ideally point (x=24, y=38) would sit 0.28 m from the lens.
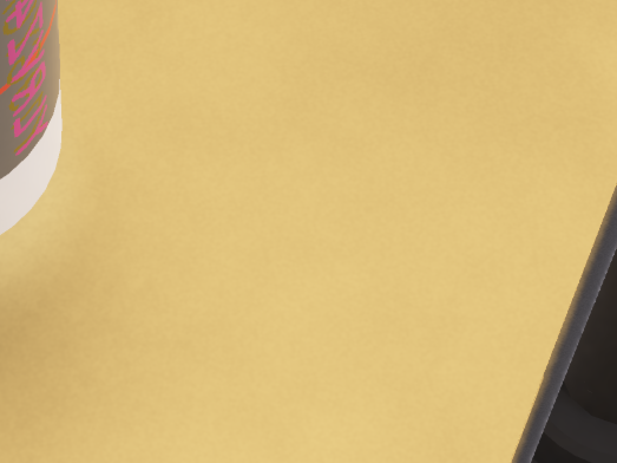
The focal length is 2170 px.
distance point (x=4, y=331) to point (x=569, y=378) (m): 0.641
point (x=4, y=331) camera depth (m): 0.314
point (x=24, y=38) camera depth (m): 0.288
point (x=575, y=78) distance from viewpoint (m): 0.344
